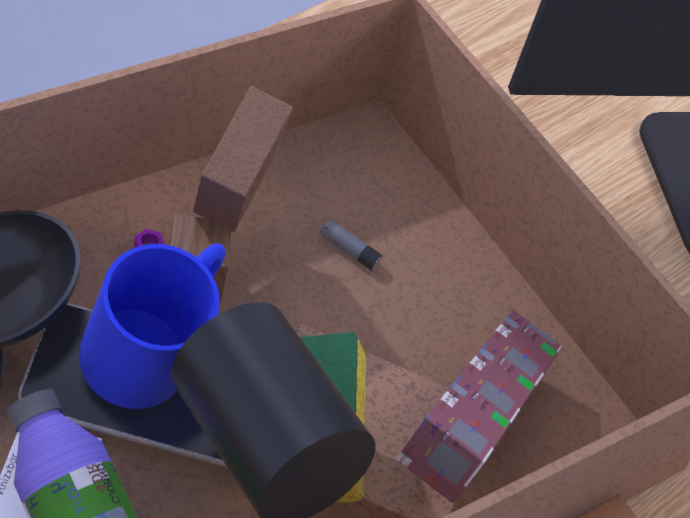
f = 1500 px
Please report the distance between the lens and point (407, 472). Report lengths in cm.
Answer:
99.5
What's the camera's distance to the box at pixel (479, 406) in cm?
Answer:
95.3
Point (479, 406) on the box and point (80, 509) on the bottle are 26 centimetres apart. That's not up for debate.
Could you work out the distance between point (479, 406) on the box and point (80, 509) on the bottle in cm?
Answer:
26
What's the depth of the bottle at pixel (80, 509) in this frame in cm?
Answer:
87.2
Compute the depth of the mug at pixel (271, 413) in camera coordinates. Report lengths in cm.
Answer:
83.5
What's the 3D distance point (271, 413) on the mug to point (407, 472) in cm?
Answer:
19.8
